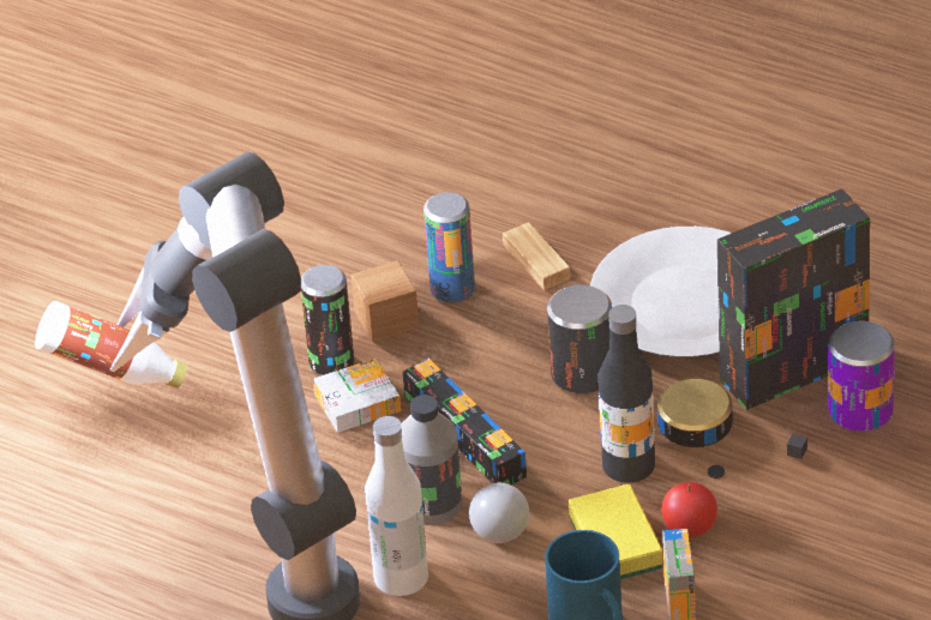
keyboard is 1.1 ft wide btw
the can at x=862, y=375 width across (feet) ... 0.2
